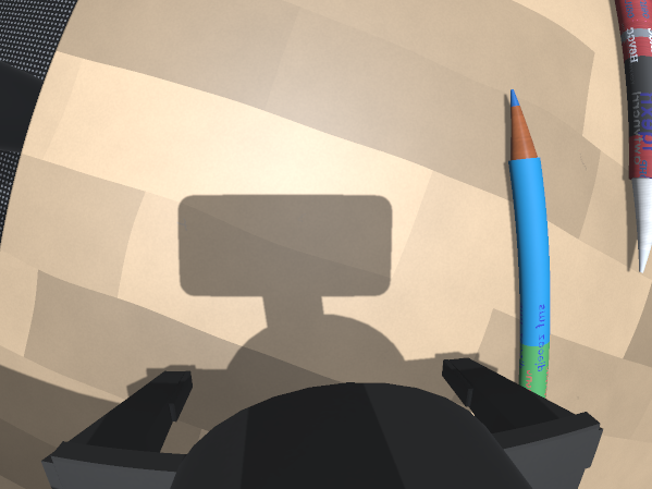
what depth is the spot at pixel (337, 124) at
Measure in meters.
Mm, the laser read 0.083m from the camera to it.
0.083m

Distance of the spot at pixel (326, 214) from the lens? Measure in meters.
0.085m

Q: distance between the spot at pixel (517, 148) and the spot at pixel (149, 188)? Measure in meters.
0.08m

